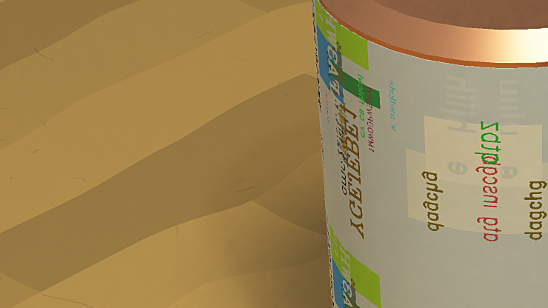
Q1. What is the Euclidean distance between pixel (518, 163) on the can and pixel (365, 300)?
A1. 5 cm

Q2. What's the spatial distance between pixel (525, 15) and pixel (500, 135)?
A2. 2.1 cm

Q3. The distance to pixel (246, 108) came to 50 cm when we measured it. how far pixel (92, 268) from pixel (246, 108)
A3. 7.1 cm

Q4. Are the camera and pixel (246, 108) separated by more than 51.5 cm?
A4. Nope

